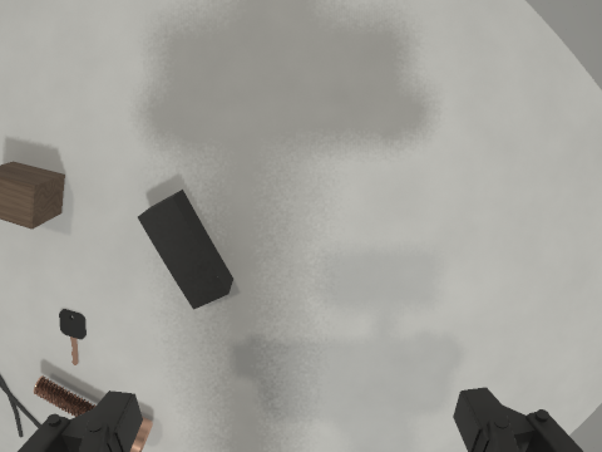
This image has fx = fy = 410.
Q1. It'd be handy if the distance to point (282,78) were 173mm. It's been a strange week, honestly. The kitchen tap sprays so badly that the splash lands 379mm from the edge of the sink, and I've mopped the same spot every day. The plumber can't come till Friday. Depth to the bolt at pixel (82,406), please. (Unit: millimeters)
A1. 292mm

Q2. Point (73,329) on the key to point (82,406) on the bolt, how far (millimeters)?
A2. 69mm

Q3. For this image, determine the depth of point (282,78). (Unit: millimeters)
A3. 246mm

